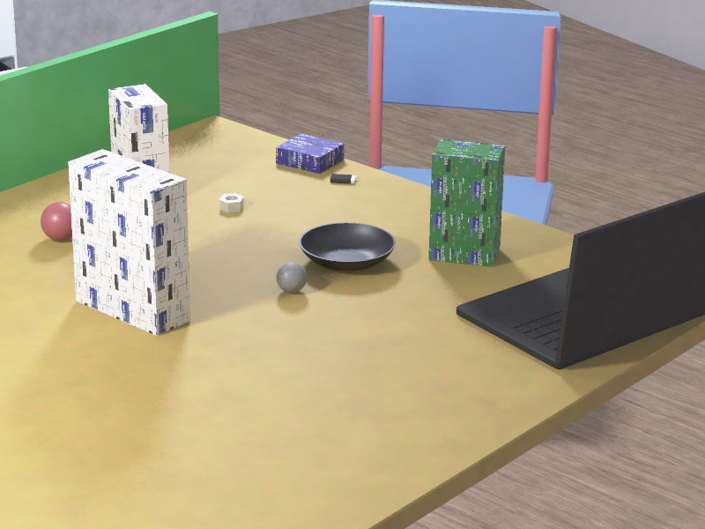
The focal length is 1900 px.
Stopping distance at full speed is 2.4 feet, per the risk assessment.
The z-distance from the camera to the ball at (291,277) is 8.5 feet.
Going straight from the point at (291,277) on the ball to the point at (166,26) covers 2.3 feet.
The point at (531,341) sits 8.1 feet from the camera.
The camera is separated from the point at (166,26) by 10.2 feet.
